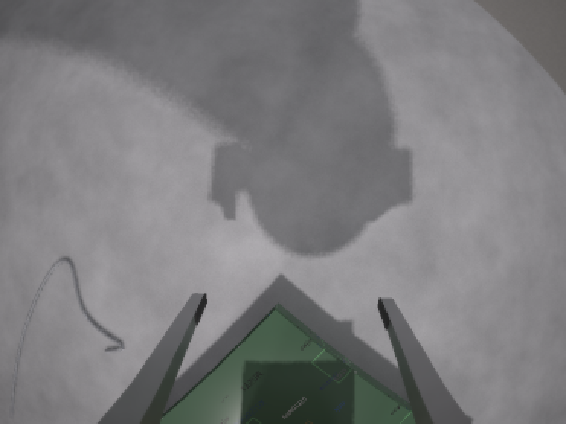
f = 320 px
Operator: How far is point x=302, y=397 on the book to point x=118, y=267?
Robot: 147 millimetres
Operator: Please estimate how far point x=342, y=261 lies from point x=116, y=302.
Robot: roughly 158 millimetres
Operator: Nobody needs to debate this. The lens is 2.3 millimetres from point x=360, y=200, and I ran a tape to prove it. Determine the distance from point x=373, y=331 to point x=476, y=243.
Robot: Approximately 97 millimetres.
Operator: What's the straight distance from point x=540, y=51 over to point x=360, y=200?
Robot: 2014 millimetres
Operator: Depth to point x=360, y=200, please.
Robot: I think there's been a mix-up: it looks like 208 millimetres, not 2.3 millimetres.
